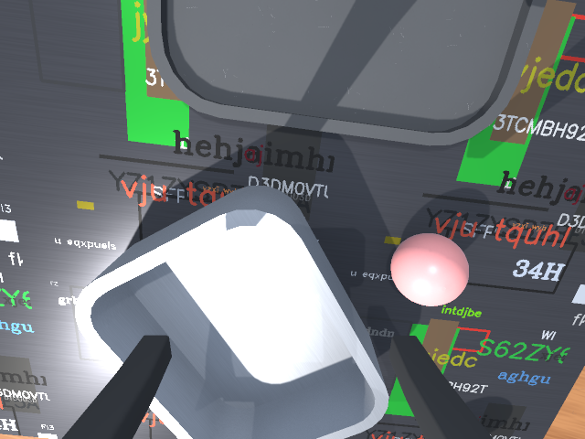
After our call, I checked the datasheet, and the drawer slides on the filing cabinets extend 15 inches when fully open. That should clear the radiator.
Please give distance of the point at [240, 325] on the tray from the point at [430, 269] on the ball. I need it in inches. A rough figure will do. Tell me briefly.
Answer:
Estimated: 5 inches.
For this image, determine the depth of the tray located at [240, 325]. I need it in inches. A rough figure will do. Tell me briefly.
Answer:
Maybe 8 inches.
